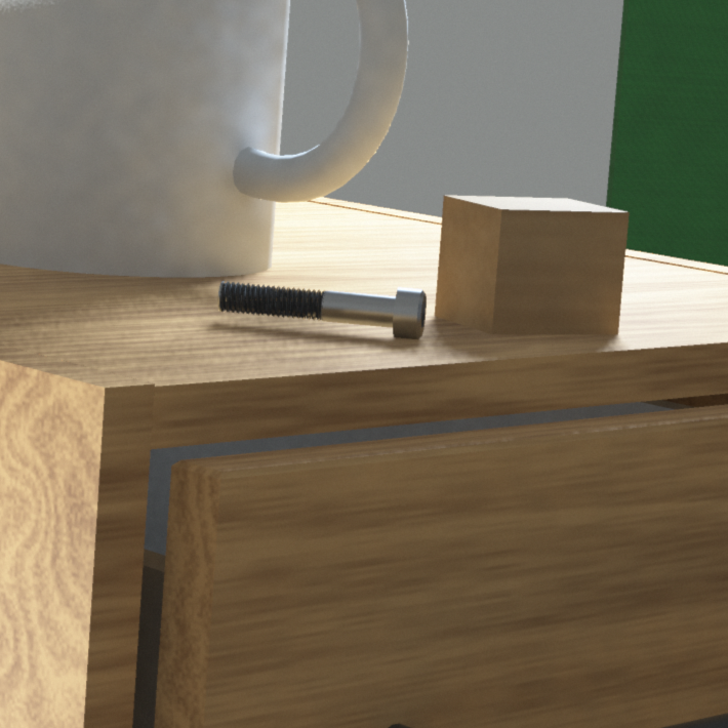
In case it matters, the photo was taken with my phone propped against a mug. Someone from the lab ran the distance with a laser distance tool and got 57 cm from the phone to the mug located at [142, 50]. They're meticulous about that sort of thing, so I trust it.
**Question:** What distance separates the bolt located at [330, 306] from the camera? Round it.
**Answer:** The depth is 52 cm.

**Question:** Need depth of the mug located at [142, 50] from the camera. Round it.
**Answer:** It's 57 cm away.

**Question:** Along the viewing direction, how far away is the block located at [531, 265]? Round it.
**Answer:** It's 53 cm away.

